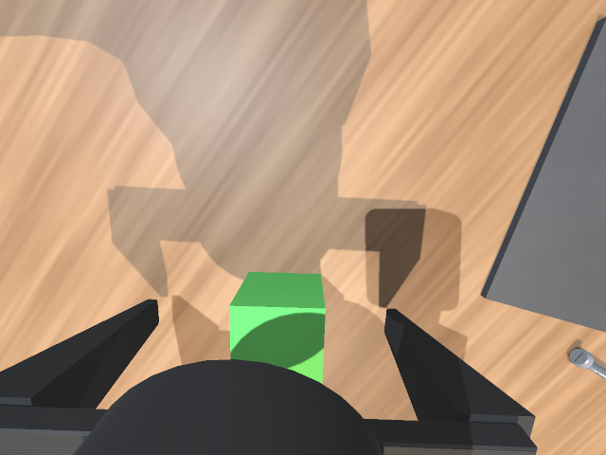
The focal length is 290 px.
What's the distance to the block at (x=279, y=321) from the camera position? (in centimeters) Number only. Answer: 9.3
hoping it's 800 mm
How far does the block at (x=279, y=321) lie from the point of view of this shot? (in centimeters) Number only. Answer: 9.3
